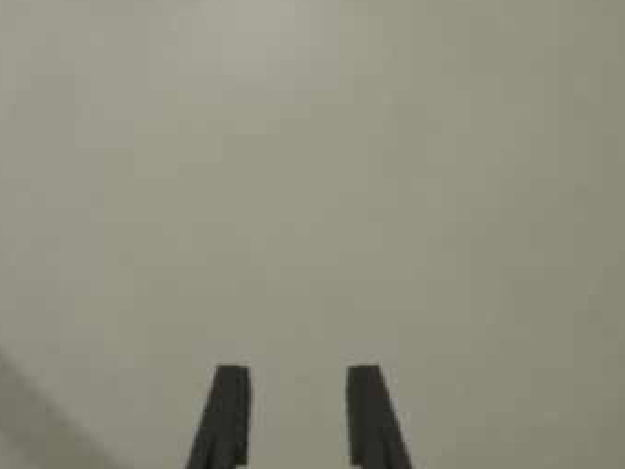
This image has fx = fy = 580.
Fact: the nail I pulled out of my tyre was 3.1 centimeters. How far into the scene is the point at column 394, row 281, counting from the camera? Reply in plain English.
I'd estimate 34.6 centimeters.

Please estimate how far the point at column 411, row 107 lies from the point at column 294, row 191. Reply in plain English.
8.2 centimeters or so.

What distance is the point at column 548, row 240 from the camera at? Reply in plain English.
About 33.7 centimeters from the camera.

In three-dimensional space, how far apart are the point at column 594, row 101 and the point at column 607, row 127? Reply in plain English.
Approximately 1.8 centimeters.

